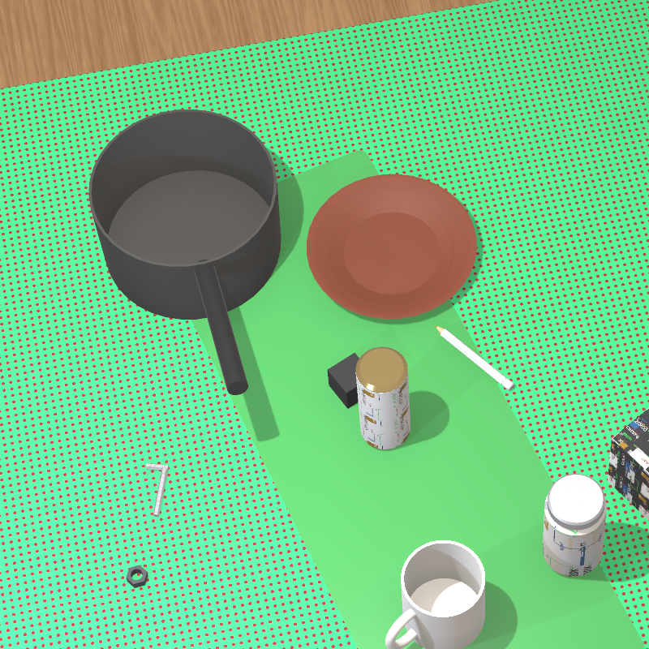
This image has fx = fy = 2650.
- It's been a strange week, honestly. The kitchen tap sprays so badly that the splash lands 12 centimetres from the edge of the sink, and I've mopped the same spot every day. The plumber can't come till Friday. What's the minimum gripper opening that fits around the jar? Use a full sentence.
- The width across the jar works out to 6 centimetres.
